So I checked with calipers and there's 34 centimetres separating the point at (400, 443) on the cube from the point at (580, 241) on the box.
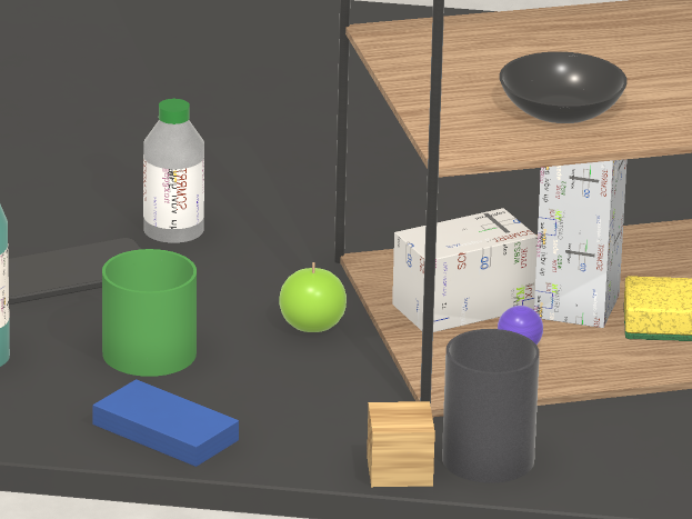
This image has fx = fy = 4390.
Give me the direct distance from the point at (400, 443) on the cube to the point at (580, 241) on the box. 34 centimetres
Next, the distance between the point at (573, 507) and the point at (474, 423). around 11 centimetres
